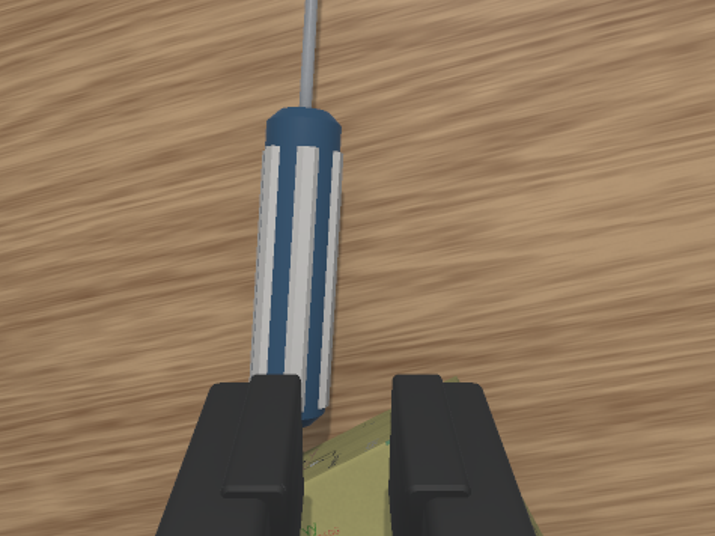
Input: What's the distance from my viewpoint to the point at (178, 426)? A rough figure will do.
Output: approx. 7 in
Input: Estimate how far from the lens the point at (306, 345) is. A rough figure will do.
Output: approx. 6 in
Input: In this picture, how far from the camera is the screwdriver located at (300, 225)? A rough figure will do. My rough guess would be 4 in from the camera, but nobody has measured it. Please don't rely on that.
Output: approx. 6 in
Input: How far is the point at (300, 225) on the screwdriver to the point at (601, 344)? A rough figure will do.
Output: approx. 3 in
